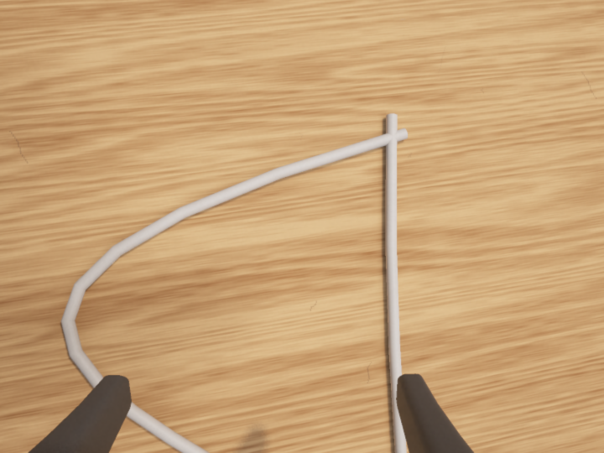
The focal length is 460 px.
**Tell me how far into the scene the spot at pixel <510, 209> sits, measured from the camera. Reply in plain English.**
8.1 inches from the camera.

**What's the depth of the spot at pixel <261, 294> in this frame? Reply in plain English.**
7.4 inches.

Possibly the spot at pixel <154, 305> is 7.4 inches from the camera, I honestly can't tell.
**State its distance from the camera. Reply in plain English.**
Depth: 7.2 inches.

